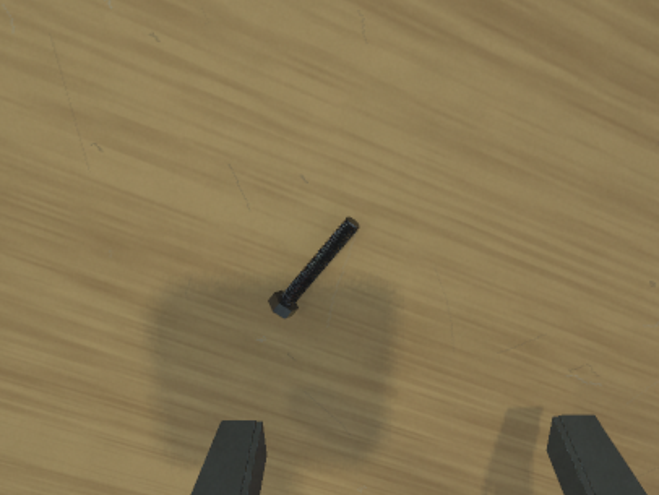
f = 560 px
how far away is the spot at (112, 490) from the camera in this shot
16.9 cm

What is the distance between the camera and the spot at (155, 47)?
11.3 cm

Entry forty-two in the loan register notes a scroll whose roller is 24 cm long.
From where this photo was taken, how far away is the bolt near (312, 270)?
12.9 cm

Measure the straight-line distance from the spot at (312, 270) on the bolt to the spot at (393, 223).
2.2 cm

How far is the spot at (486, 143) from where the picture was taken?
12 cm

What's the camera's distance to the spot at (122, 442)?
16 cm

